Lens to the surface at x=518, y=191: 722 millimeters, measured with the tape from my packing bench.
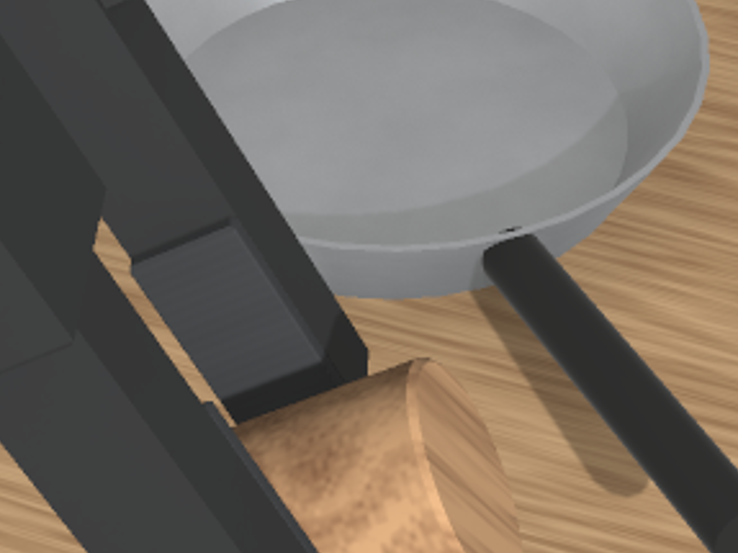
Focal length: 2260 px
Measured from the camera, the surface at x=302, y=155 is 735 millimeters away.
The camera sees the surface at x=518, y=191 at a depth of 722 millimeters.
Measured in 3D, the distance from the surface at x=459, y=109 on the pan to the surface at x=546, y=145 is 34 millimeters.
